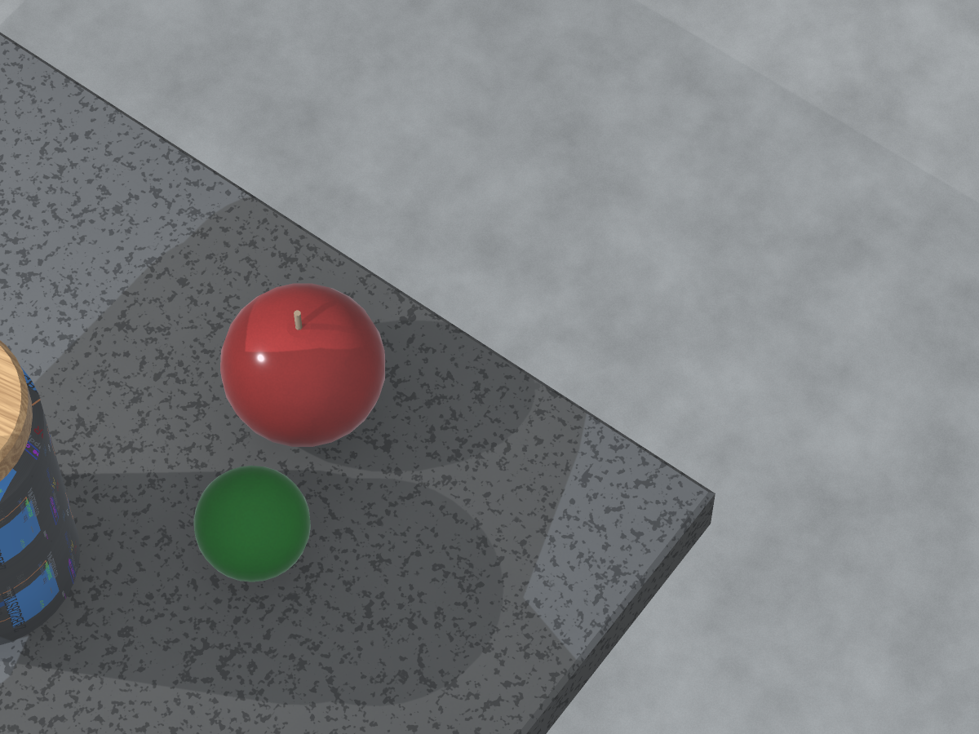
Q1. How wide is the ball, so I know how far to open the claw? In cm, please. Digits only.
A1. 4.2

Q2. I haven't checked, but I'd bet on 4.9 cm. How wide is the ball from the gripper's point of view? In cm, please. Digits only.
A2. 4.2

